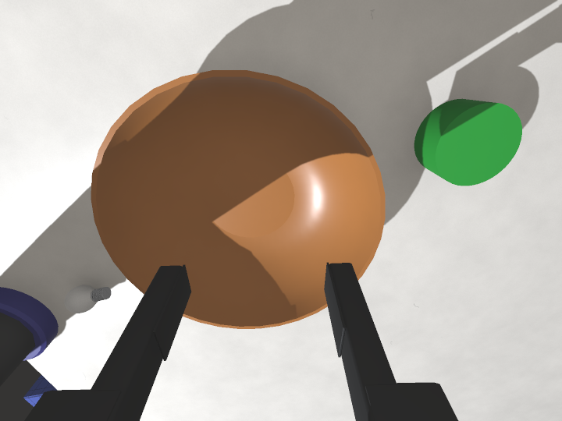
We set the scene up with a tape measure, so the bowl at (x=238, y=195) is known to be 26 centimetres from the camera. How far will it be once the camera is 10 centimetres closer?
16 centimetres
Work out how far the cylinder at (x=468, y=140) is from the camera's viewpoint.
roughly 20.8 centimetres
